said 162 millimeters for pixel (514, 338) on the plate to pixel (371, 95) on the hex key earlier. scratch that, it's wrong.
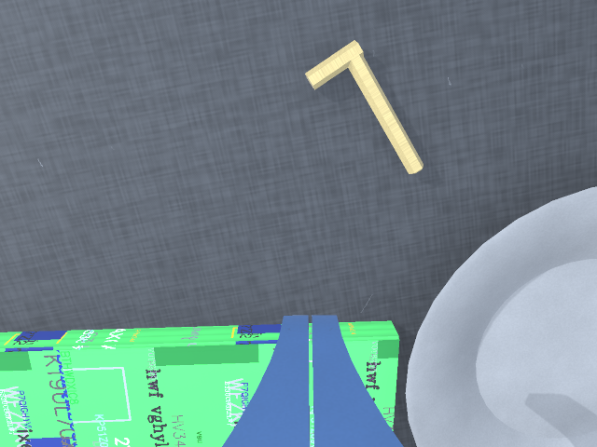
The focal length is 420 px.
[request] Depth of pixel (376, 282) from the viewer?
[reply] 177 millimeters
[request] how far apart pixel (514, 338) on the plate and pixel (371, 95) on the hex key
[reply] 122 millimeters
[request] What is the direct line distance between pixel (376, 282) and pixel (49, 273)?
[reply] 132 millimeters
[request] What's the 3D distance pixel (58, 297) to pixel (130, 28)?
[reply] 108 millimeters
